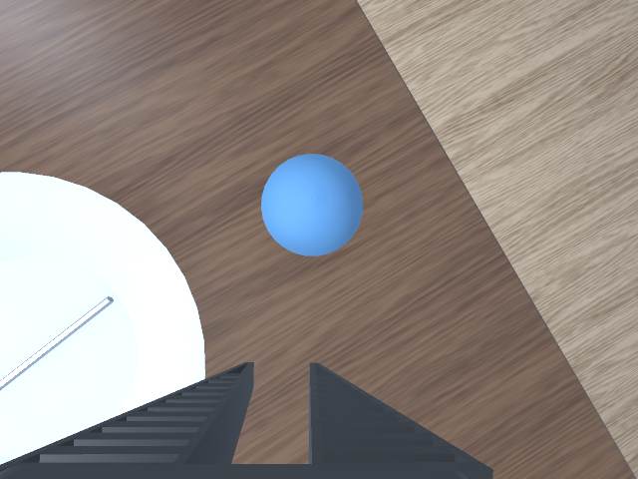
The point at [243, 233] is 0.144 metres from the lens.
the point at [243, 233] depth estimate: 0.144 metres
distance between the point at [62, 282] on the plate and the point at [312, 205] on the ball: 0.125 metres
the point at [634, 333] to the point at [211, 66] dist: 1.581 metres
